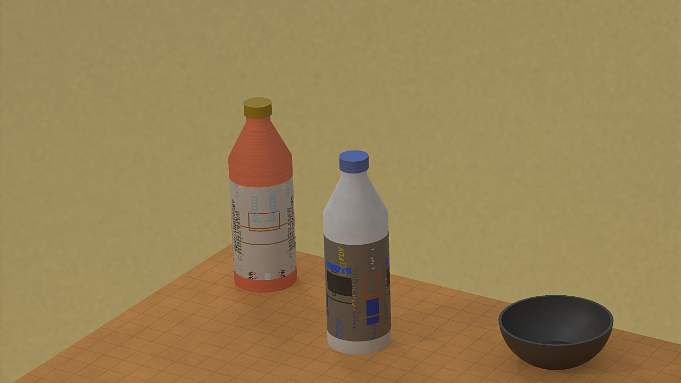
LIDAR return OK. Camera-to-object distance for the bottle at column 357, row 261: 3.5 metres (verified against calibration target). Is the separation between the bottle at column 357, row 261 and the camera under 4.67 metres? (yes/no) Yes
